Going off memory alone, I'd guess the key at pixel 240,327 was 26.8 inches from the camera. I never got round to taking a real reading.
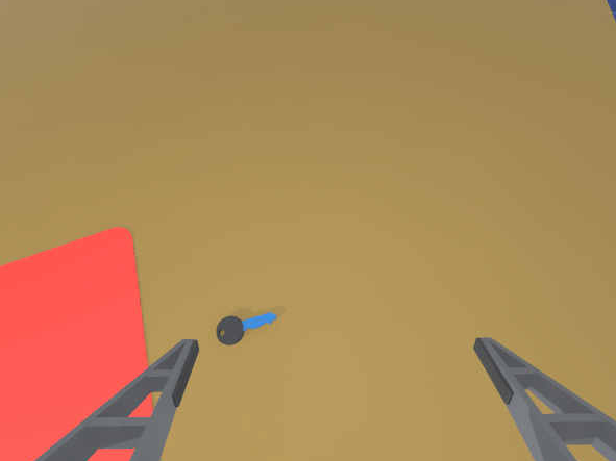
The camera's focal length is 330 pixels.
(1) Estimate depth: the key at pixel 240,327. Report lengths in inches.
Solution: Roughly 8.5 inches.
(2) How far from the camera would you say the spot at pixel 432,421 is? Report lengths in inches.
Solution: Roughly 7.5 inches.
